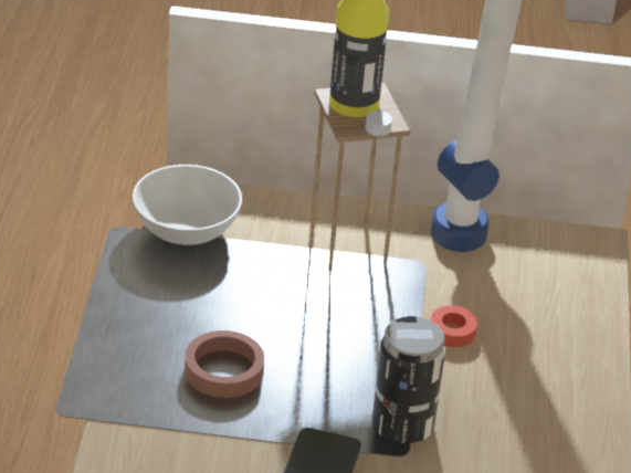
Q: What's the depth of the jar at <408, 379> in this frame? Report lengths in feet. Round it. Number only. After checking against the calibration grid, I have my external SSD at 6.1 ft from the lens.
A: 8
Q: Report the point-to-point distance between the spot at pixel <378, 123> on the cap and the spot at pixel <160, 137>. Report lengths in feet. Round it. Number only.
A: 6
